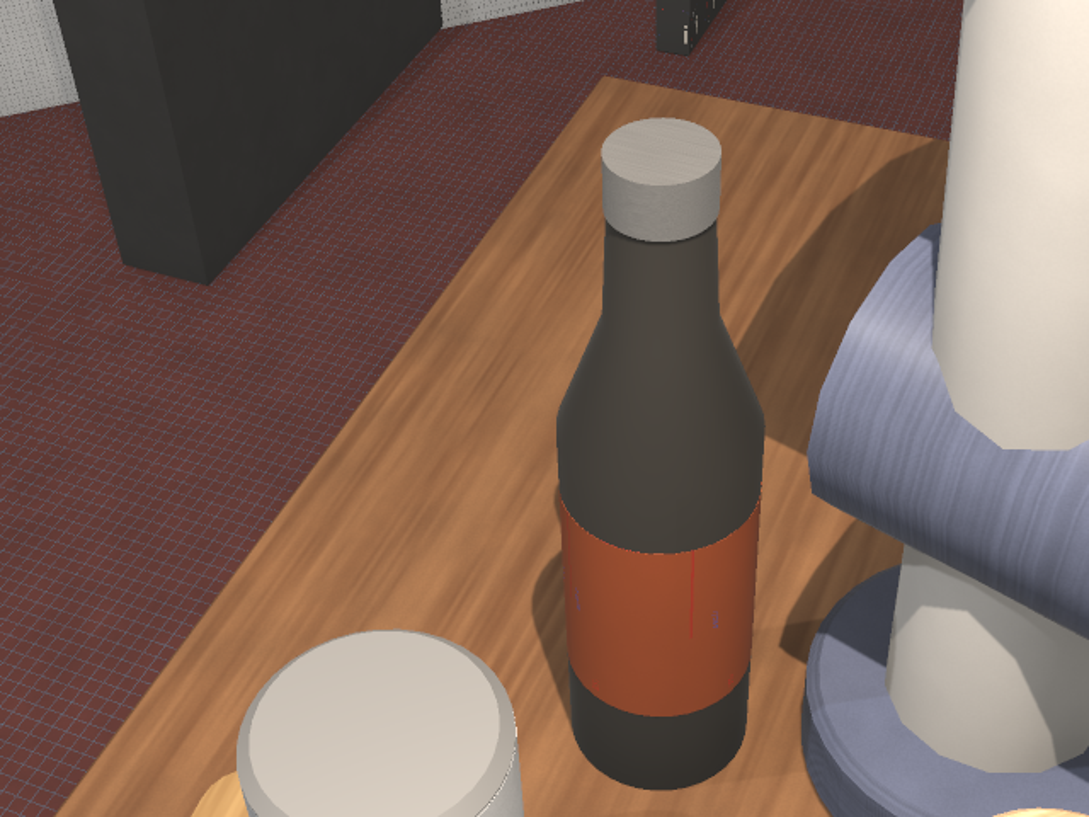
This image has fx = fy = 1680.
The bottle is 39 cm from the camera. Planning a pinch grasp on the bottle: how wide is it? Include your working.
Depth ≈ 39.0 cm (as stated)
Opposite edges: (557, 454), (763, 454)
Apparent size = 763 - 557 = 206 px
Physical size = depth * apparent size / focal length = 39.0 * 206 / 1680 = 4.8 cm
